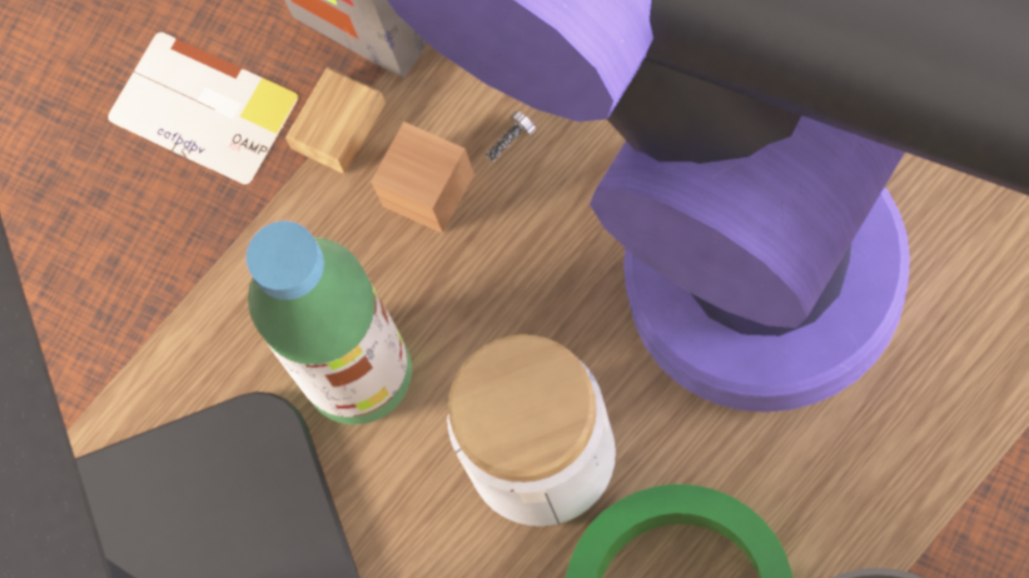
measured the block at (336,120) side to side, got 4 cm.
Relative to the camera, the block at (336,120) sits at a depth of 126 cm.
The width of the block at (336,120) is 4 cm.
